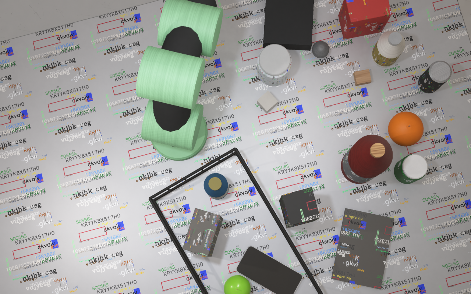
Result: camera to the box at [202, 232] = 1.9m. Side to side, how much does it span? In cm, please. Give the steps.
Depth = 190.0 cm (as stated)
Edges: (189, 228), (217, 237)
Size in pixels = sqrt((217 - 189)**2 + (237 - 228)**2) = 29 px
Focal length ~ 820 px
Real size = depth * size in pixels / focal length = 190.0 * 29 / 820 = 6.7 cm
